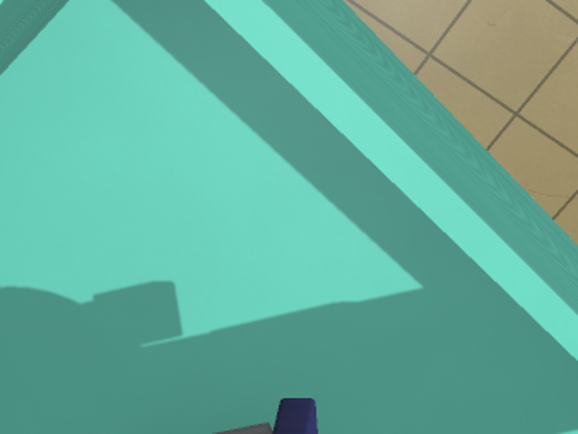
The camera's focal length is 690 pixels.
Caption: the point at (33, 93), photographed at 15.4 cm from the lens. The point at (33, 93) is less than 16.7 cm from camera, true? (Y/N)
Y
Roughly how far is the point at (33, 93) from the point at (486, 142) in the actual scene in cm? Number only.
9.6
